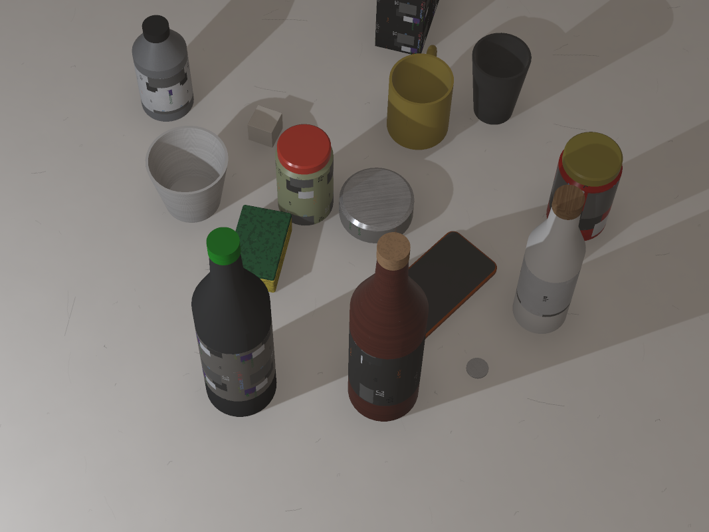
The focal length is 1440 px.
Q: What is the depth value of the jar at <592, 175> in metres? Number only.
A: 1.53
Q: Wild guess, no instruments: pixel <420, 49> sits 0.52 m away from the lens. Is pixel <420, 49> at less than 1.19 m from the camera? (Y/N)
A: N
